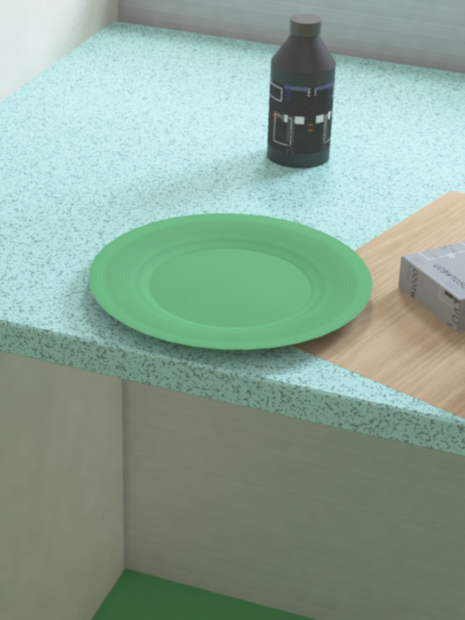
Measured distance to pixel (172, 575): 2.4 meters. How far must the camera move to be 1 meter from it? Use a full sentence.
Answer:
That would be 1.4 meters.
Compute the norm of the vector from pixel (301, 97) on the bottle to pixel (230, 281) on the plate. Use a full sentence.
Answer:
Measured point to point, pixel (301, 97) on the bottle and pixel (230, 281) on the plate are 0.284 meters apart.
